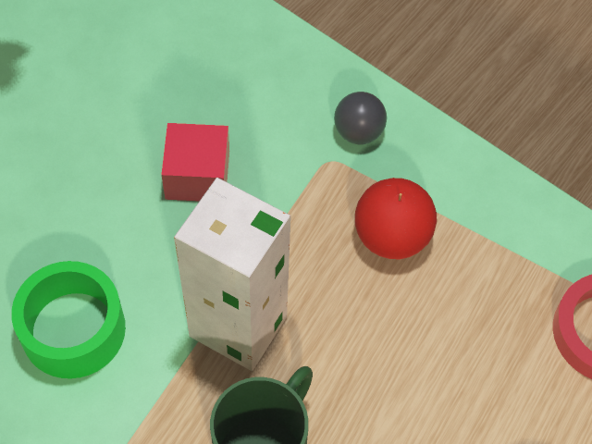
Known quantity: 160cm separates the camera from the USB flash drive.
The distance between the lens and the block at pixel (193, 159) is 110cm.
